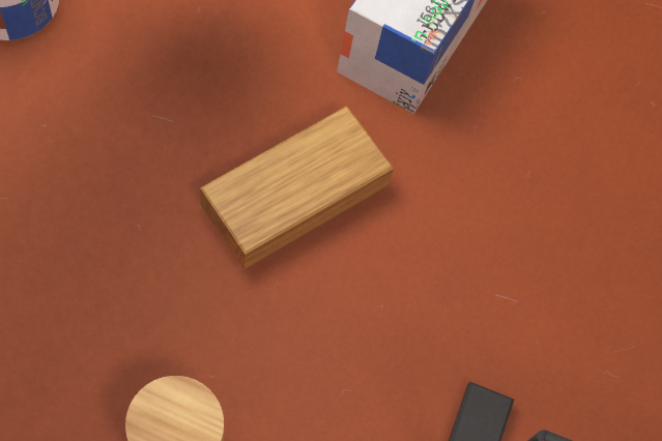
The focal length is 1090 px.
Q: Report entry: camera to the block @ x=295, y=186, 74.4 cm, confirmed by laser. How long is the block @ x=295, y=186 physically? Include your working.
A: Distance from the camera ≈ 74.4 cm (your figure)
Edge pixels: (219, 230), (372, 141)
Size in pixels = √((372 − 219)² + (230 − 141)²) = 177 px
True size = distance from the camera × size in pixels / focal length = 74.4 × 177 / 1090 = 12.1 cm
